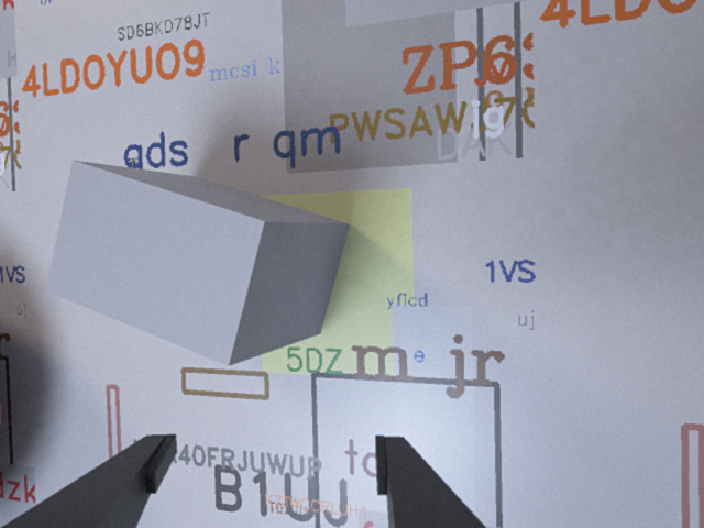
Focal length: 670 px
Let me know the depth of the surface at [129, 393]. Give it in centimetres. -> 26.5
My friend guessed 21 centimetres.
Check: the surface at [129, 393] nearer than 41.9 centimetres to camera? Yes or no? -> yes
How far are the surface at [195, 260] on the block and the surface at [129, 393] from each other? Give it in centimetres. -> 10.9
